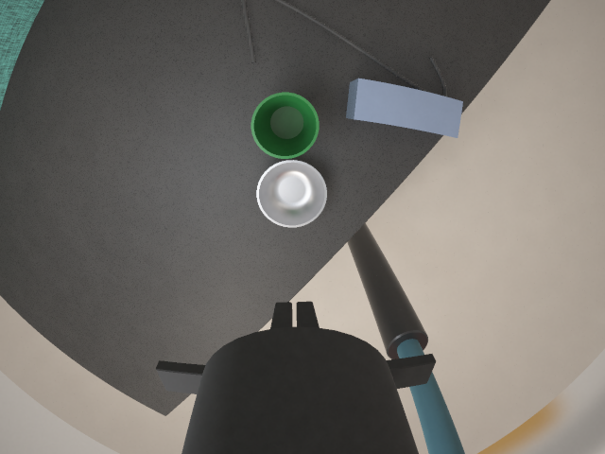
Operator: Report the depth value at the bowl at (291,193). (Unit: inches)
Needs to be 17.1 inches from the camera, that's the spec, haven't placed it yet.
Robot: Around 15.8 inches.
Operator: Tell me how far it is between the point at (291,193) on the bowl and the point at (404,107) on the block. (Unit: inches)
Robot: Around 7.5 inches.
